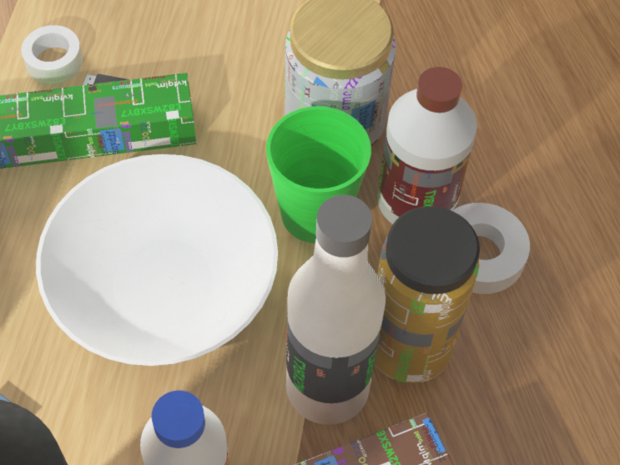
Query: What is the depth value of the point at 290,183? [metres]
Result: 0.78 meters
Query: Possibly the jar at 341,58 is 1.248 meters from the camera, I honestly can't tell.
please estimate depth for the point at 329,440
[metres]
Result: 0.781 meters
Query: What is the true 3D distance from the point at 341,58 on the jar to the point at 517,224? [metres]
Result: 0.187 meters
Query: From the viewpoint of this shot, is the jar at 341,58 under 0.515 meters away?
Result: nope
